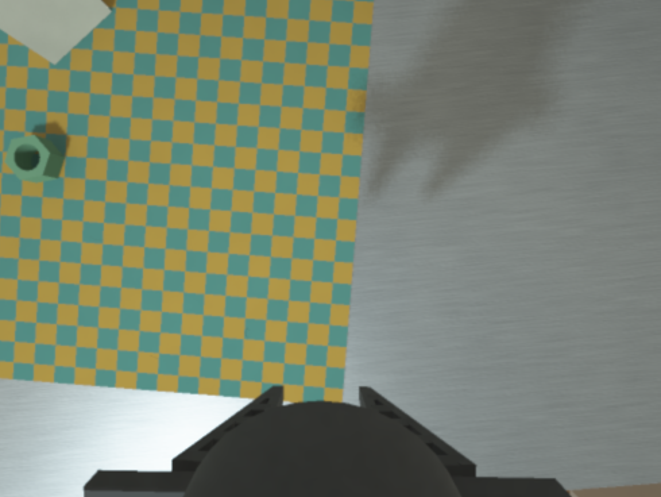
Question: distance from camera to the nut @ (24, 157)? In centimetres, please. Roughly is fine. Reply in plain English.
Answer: The nut @ (24, 157) is at a depth of 21 cm.

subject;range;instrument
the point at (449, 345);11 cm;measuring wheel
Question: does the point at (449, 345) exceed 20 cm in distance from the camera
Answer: Nope

